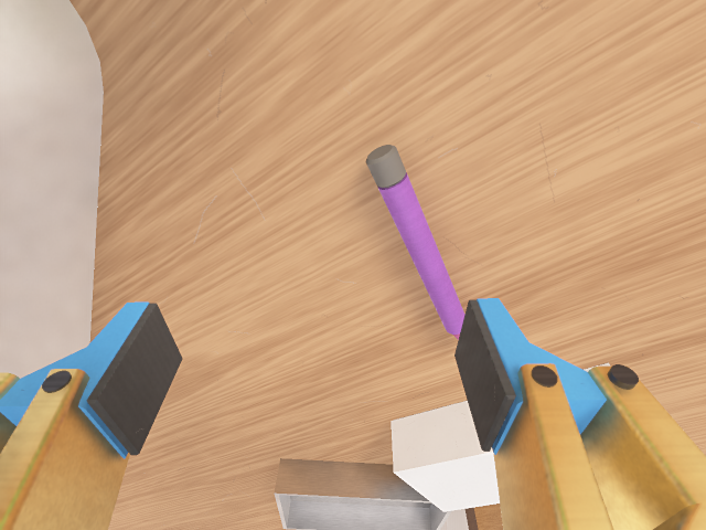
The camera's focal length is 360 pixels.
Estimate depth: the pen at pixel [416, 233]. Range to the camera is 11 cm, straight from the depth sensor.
11 cm

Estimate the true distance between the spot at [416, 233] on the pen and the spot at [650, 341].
Around 12.3 cm

